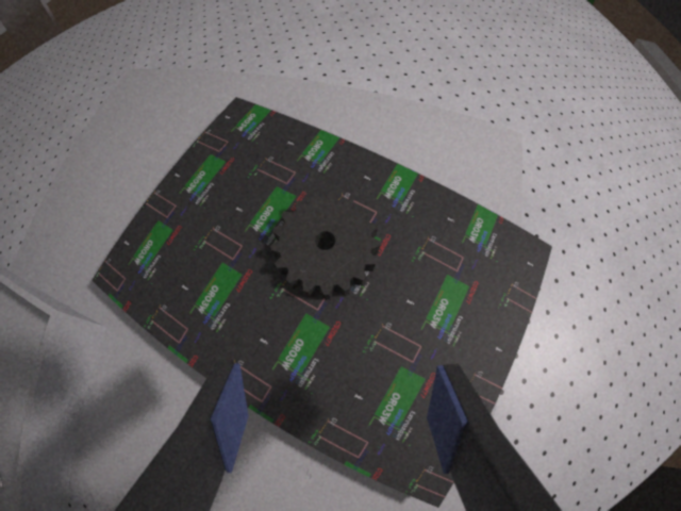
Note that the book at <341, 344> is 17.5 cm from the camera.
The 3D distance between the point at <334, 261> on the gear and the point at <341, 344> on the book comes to 4.3 cm.
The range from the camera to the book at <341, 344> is 17.5 cm.
